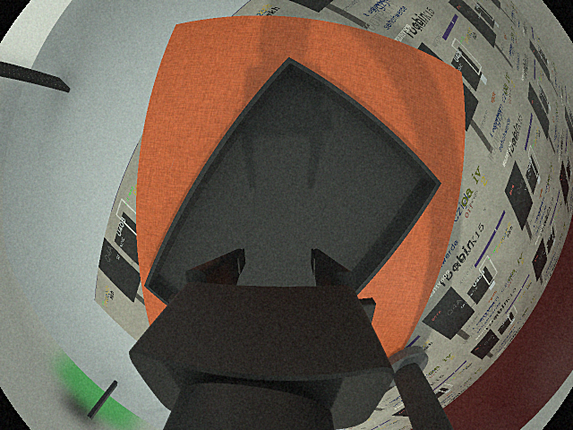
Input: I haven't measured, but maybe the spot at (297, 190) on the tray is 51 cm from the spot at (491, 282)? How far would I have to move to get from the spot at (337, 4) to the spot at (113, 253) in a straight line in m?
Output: 0.476
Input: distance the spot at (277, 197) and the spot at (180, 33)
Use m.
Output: 0.265
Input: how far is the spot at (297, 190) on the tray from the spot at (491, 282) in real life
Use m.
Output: 0.381
